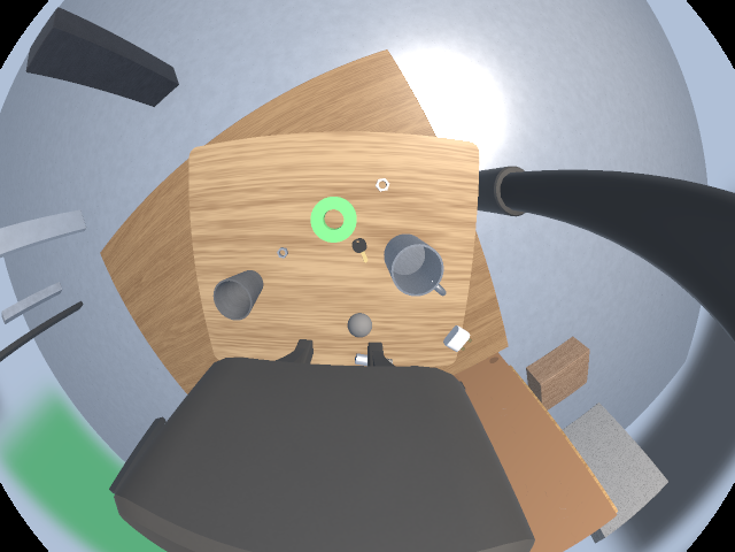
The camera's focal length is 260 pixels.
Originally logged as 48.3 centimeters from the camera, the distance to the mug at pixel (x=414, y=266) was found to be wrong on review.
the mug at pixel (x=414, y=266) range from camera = 43.7 centimeters
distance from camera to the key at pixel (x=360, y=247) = 42.5 centimeters
